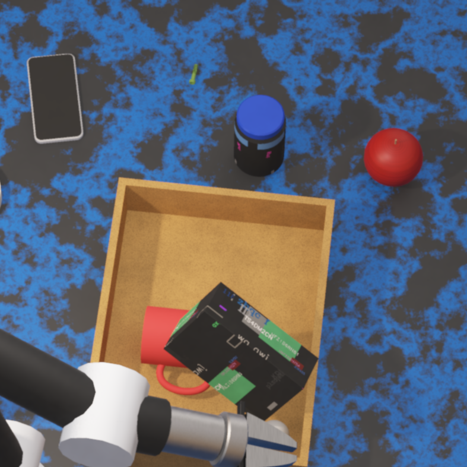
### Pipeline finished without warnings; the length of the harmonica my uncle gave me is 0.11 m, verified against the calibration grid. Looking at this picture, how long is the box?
0.18 m

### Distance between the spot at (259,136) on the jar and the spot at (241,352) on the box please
0.36 m

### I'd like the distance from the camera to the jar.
3.28 m

